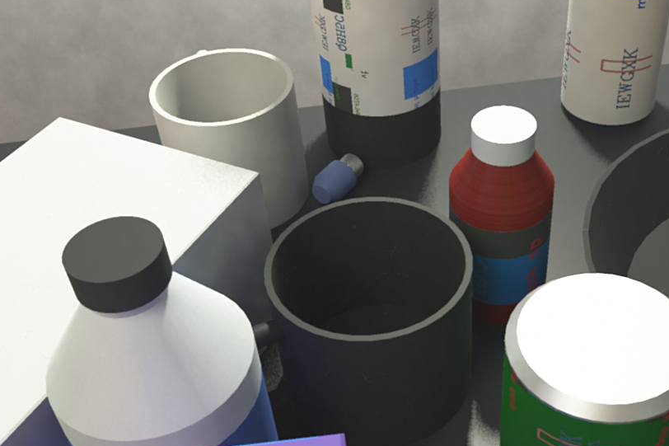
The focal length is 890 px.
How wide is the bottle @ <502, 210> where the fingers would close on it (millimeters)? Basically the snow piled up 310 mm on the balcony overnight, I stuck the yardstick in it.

The true width of the bottle @ <502, 210> is 49 mm.

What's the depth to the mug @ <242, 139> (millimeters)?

Relative to the camera, the mug @ <242, 139> sits at a depth of 480 mm.

